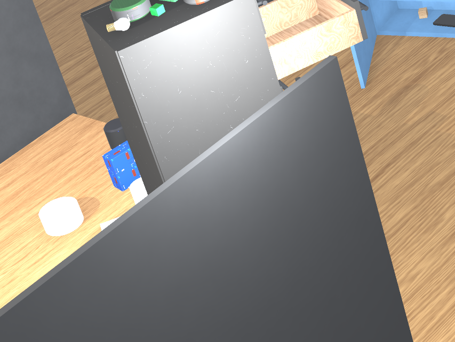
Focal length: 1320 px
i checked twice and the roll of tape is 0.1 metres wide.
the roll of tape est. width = 0.1 metres.
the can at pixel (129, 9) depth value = 2.74 metres.
